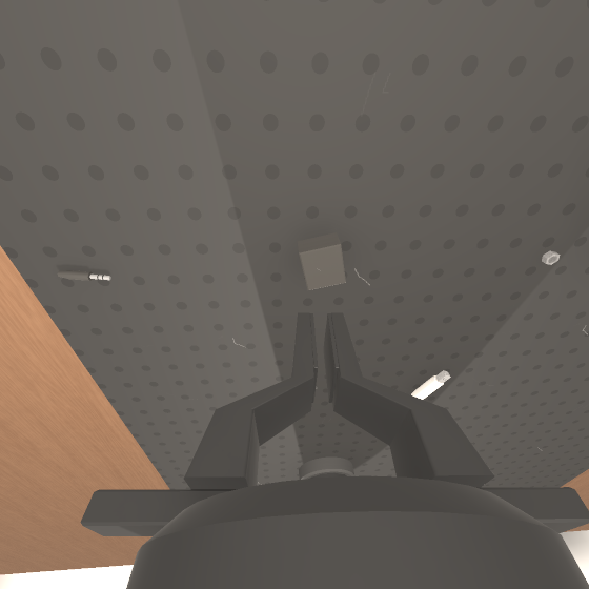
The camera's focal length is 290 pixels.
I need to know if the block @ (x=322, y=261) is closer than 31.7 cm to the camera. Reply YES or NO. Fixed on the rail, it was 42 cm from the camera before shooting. NO.
